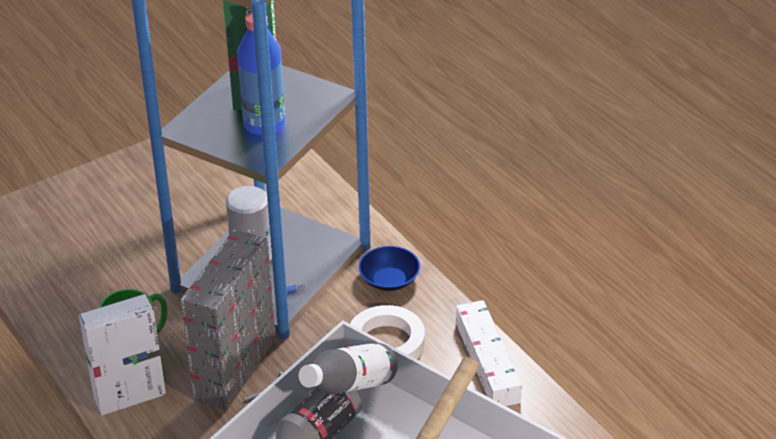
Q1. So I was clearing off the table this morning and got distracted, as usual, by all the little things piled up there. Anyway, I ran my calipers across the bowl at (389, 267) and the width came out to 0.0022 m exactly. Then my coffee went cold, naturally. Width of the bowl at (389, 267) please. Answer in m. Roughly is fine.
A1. It looks closer to 0.1 m, so I'd double-check that 0.0022 m.

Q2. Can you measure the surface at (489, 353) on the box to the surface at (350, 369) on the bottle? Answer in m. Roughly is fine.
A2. 0.3 m

